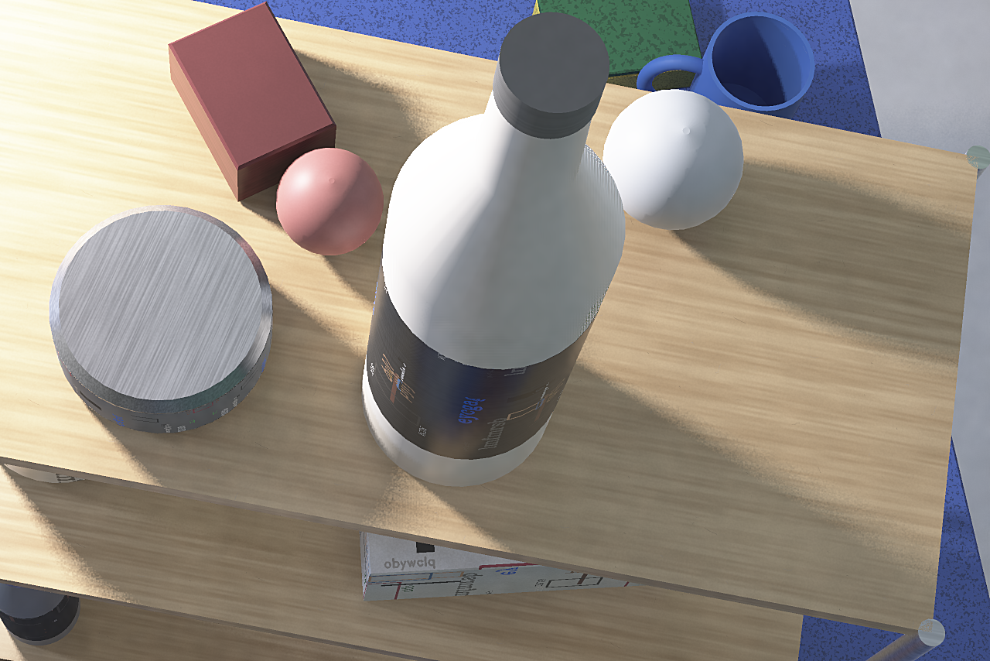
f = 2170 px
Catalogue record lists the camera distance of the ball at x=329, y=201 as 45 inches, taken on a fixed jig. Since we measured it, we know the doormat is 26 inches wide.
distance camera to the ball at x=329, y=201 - 45 inches.
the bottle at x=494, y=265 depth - 35 inches.
